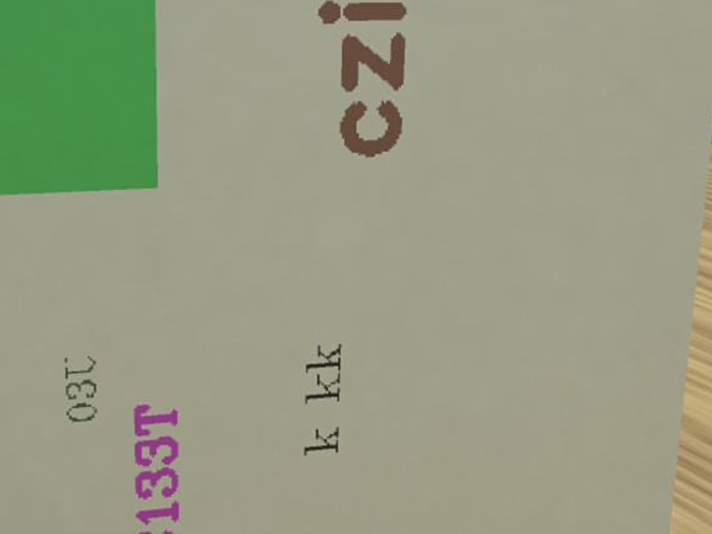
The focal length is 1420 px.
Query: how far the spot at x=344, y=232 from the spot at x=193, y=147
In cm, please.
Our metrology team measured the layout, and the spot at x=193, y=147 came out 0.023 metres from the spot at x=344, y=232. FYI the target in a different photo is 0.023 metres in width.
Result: 2.3
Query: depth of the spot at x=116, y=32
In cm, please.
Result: 16.7
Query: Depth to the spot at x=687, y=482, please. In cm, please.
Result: 34.1
